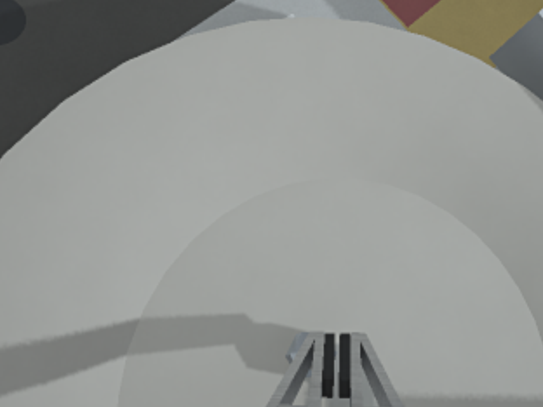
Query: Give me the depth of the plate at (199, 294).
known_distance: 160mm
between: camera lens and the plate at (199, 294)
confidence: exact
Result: 160mm
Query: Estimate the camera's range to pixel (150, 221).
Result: approximately 158mm
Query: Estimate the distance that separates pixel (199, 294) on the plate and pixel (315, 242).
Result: approximately 32mm
